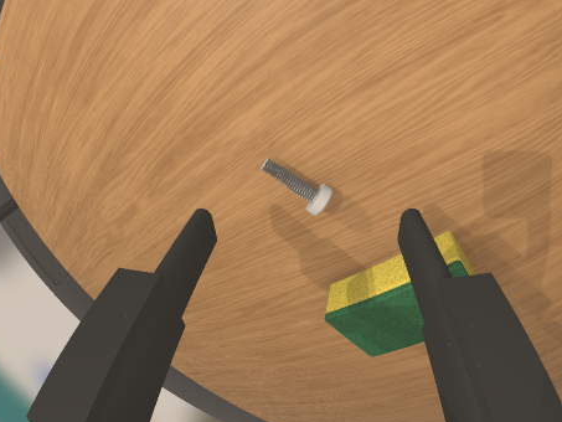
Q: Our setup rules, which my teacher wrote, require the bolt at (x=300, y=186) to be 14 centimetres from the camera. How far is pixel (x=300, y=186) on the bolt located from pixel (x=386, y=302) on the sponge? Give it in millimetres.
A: 90 millimeters
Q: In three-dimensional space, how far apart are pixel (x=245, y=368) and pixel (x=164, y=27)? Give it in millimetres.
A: 393 millimeters
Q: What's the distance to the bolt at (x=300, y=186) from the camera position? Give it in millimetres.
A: 167 millimeters
